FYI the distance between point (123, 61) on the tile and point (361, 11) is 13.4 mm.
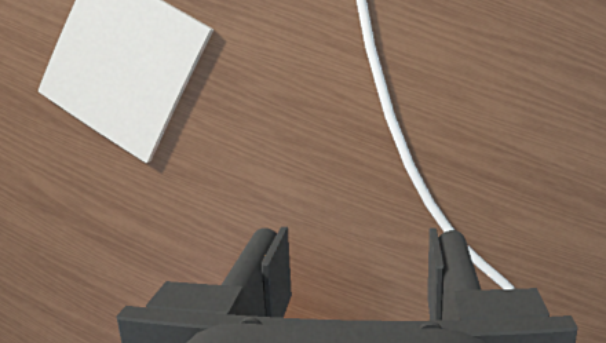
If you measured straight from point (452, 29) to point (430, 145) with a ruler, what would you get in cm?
About 6.1 centimetres.

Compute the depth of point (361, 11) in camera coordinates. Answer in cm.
About 29 centimetres.

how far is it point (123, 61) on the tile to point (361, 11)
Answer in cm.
I think there's been a mix-up: it looks like 13.4 centimetres, not 13.4 mm.

